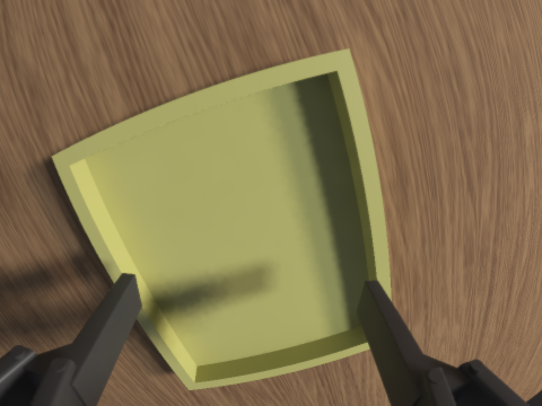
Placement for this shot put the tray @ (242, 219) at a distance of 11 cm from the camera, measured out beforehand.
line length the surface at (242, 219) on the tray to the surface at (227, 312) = 4.6 cm
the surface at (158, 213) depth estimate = 10.6 cm
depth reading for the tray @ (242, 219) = 11 cm
